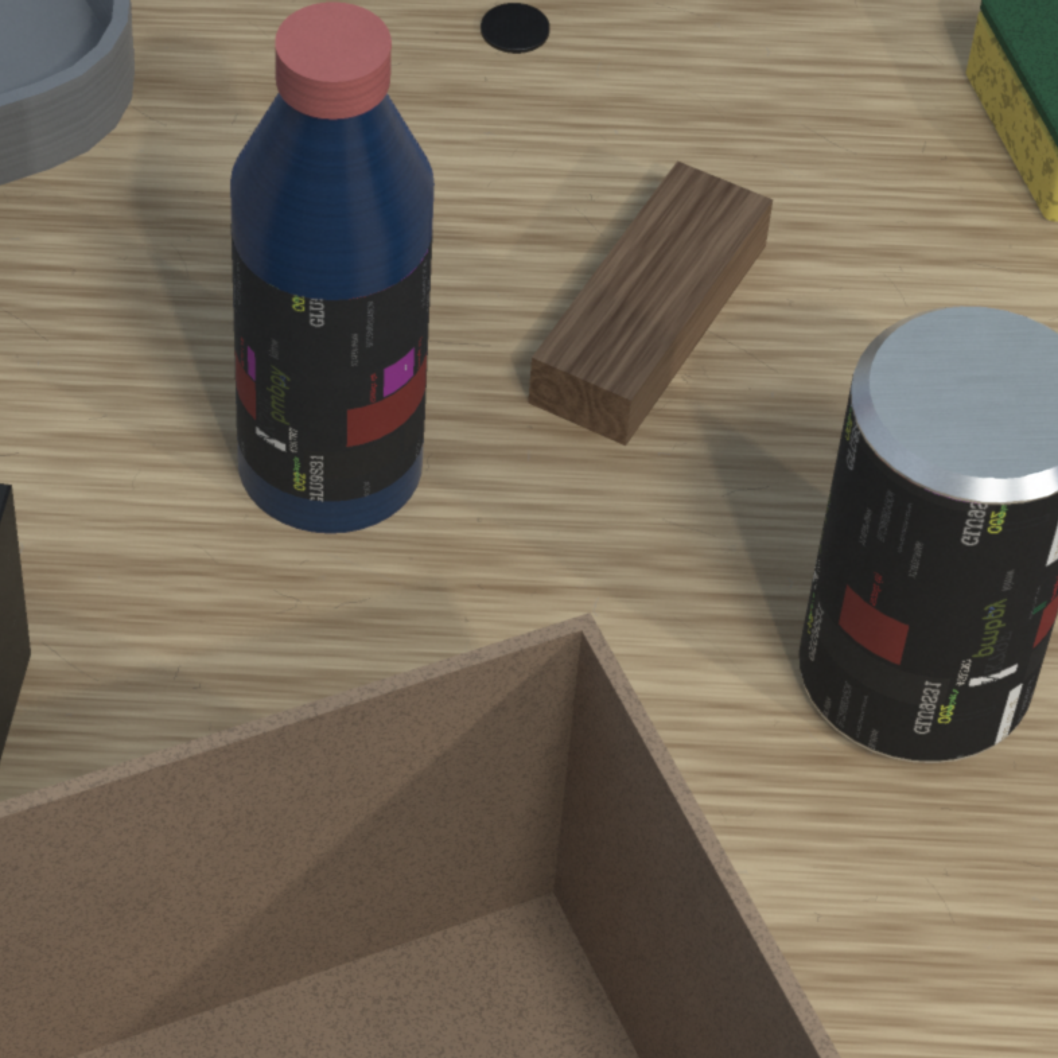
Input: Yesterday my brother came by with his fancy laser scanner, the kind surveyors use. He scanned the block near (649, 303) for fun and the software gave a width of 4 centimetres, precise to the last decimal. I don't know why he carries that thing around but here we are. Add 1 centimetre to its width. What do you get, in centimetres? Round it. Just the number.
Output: 5
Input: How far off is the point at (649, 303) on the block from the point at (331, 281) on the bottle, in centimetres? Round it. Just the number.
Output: 16
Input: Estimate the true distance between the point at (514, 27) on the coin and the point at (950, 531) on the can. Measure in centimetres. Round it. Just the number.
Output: 35
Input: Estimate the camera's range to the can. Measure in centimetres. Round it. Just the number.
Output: 86
